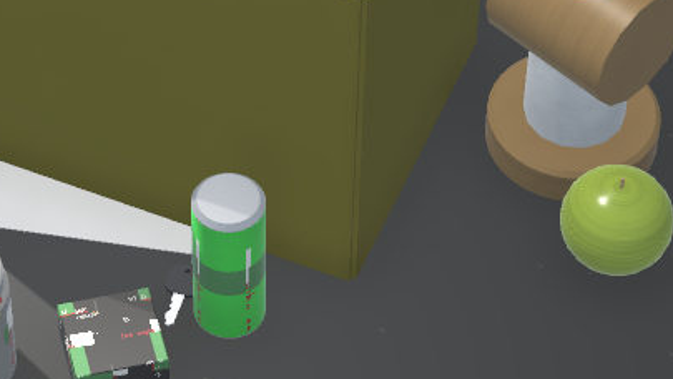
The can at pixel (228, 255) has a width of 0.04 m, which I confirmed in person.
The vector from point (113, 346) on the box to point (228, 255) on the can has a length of 0.09 m.
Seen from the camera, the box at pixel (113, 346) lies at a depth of 1.62 m.
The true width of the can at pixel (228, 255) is 0.04 m.
